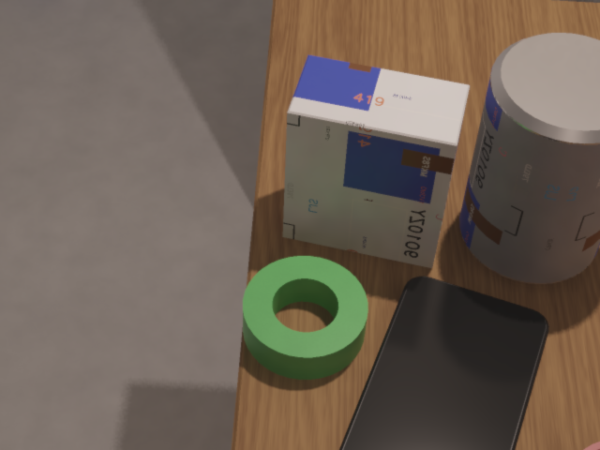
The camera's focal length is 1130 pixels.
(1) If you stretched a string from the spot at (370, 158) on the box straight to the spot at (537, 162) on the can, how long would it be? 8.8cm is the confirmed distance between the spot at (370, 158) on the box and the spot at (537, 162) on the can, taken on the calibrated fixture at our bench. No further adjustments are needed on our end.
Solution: 8.8cm.
